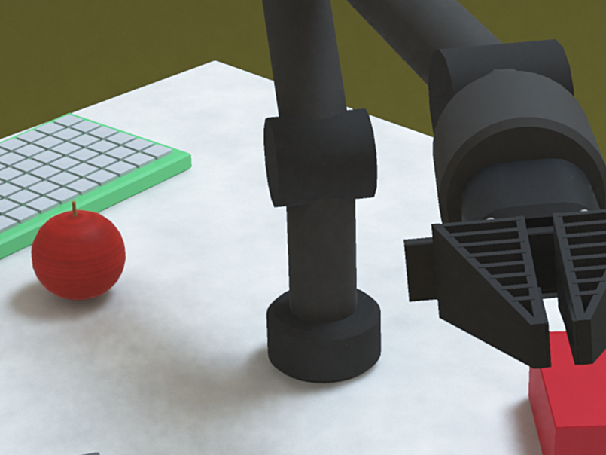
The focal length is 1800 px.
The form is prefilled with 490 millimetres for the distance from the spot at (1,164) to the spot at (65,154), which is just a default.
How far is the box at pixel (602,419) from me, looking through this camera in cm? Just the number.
94
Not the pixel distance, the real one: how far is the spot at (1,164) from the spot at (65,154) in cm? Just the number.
4.7
